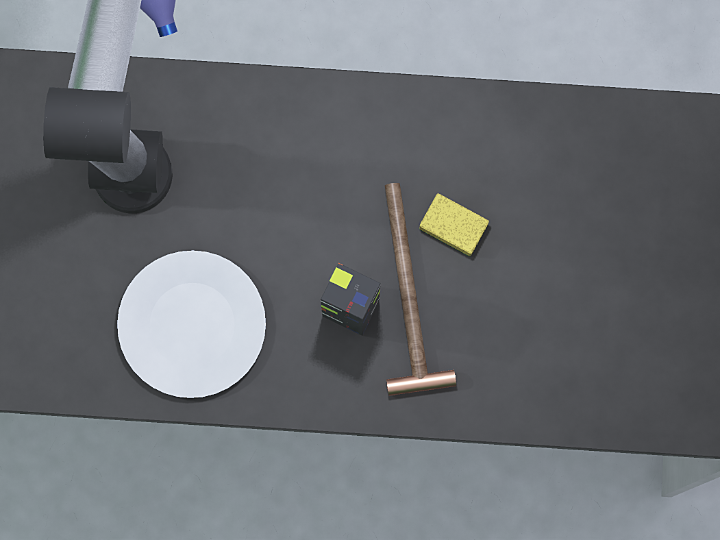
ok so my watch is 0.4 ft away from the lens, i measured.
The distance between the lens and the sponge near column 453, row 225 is 13 ft.
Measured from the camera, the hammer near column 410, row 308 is 13 ft away.
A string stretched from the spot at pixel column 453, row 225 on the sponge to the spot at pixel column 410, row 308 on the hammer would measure 0.5 ft.
